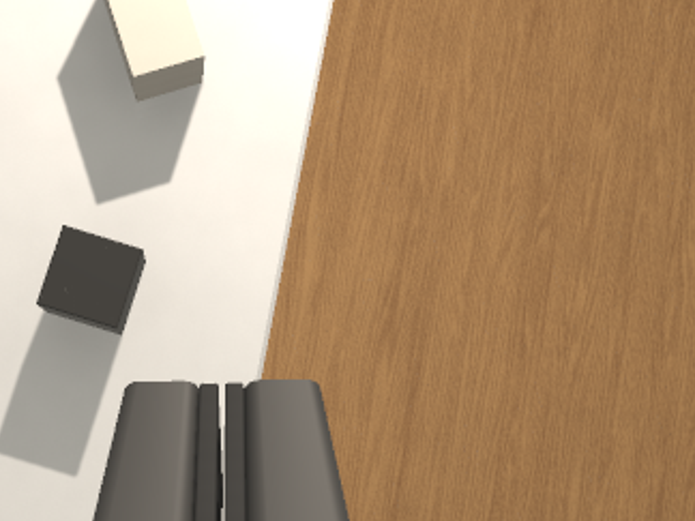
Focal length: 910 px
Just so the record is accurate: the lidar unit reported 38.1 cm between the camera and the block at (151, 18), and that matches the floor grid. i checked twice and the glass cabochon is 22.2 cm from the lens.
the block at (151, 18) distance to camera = 38.1 cm.
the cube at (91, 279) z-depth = 35.7 cm.
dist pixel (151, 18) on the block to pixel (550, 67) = 123.1 cm.
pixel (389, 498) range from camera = 136.8 cm.
